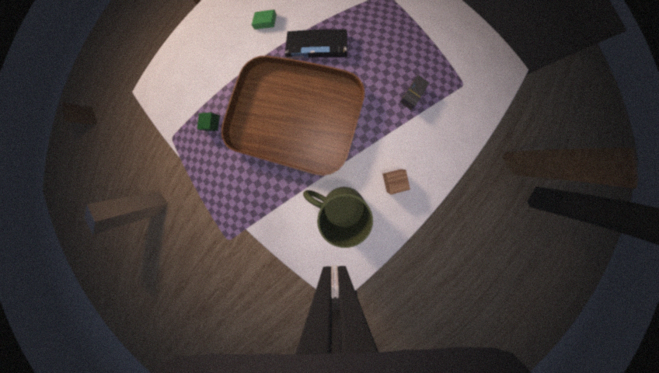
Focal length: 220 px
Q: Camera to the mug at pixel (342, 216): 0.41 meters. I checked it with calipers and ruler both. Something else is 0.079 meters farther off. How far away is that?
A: 0.489 meters.
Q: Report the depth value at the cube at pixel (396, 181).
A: Roughly 0.366 meters.
